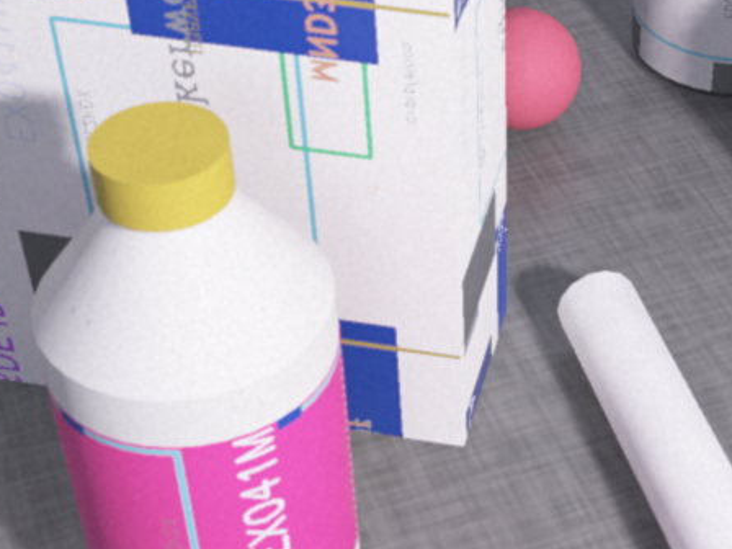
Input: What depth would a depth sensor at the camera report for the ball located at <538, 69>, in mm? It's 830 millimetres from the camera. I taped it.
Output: 830 millimetres
